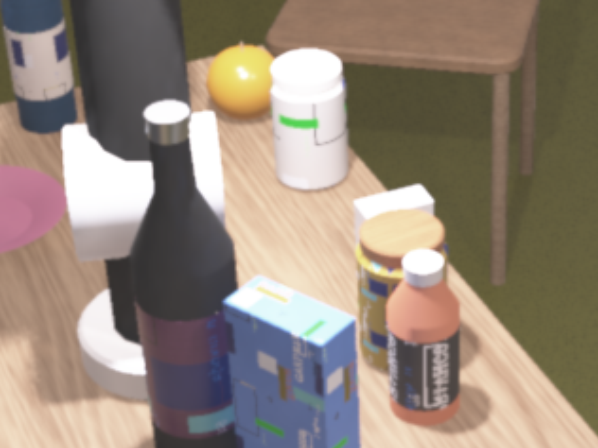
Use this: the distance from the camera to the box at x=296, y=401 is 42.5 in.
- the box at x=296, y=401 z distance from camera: 42.5 in
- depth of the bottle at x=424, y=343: 46.1 in
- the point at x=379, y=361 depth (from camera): 49.6 in
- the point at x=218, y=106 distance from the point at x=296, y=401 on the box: 21.8 in
